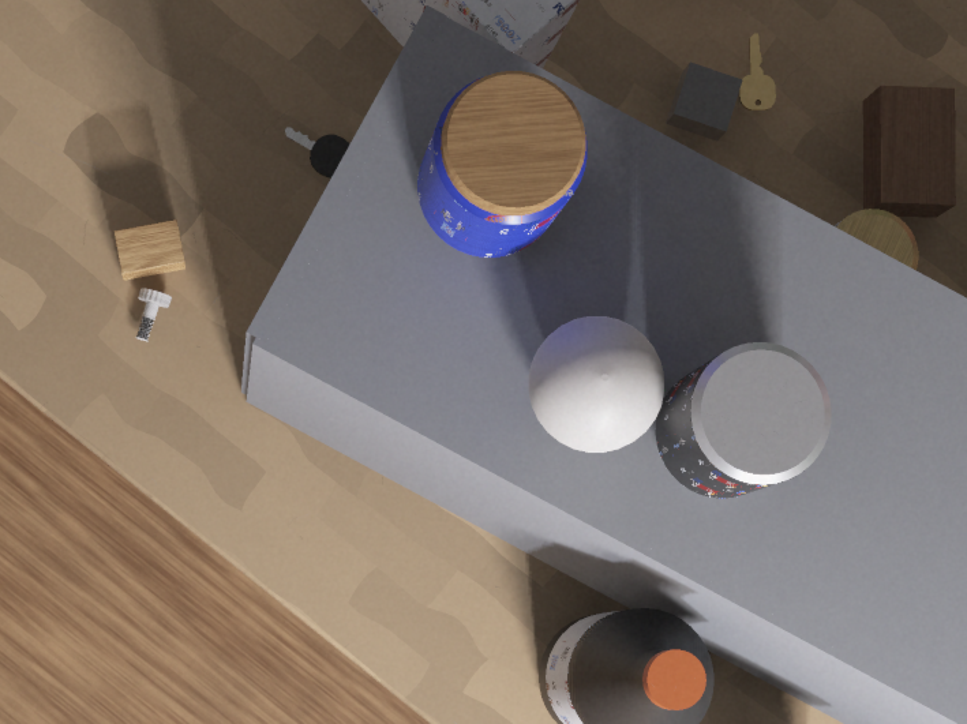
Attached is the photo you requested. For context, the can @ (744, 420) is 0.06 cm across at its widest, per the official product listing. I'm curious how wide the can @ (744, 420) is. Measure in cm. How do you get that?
0.06 cm can't be right, so I'll go by the picture.
Distance from the camera ≈ 137.9 cm
Endpoints: (712, 359), (773, 482)
Size in pixels = √((773 − 712)² + (482 − 359)²) = 137 px
Focal length ≈ 2990 px
Real size = distance from the camera × size in pixels / focal length = 137.9 × 137 / 2990 = 6.3 cm
